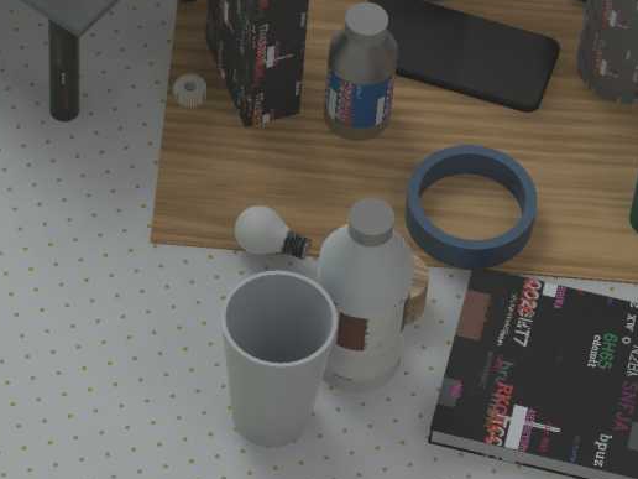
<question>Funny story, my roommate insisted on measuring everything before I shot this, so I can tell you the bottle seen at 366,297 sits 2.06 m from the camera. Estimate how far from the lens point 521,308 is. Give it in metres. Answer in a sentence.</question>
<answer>The depth of point 521,308 is 2.17 m.</answer>
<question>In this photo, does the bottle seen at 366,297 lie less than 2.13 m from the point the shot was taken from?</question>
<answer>Yep.</answer>
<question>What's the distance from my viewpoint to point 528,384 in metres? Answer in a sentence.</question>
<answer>Seen from the camera, point 528,384 lies at a depth of 2.14 m.</answer>
